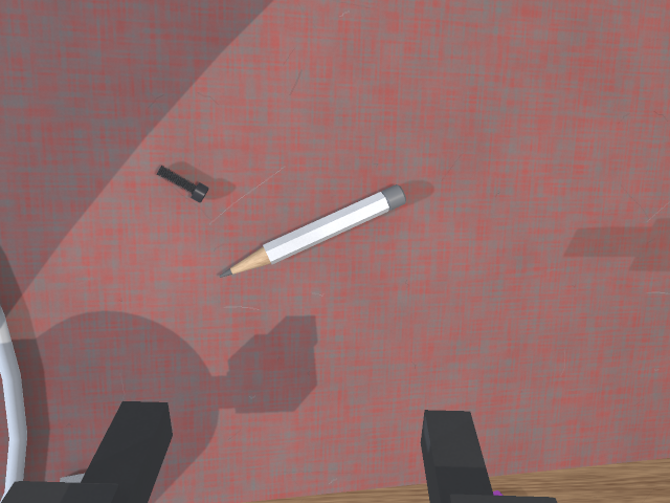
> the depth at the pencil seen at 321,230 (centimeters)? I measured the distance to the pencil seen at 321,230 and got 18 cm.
Depth: 18 cm.
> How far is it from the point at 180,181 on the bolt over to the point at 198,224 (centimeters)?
Straight line: 1.5 cm.
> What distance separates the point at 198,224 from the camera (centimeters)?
Depth: 17.8 cm.
